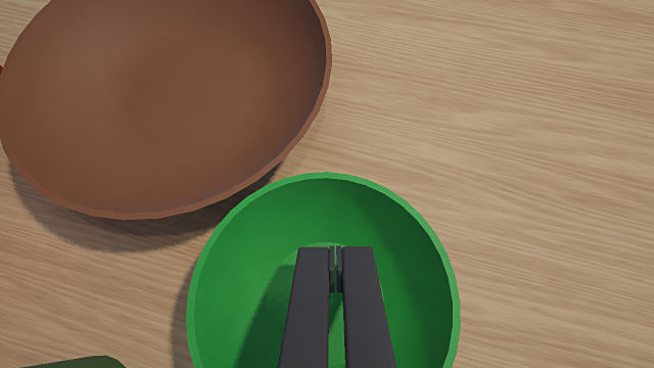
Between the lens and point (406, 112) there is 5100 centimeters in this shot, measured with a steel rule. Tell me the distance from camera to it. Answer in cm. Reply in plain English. It looks closer to 20.5 centimeters, so I'd double-check that 5100 centimeters.
